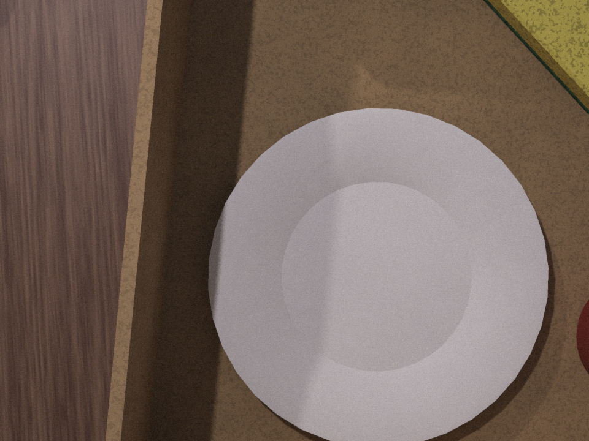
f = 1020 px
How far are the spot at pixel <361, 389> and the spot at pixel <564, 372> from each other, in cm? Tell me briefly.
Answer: Just about 12.2 cm.
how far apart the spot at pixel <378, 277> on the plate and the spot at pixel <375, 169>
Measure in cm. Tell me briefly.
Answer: Looks like 6.3 cm.
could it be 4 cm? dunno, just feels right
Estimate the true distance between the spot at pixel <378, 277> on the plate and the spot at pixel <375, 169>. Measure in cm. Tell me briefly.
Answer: Straight line: 6.3 cm.
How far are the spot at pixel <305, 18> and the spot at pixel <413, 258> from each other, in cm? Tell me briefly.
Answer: roughly 15.6 cm
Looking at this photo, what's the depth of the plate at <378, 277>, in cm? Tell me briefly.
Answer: About 60.3 cm from the camera.
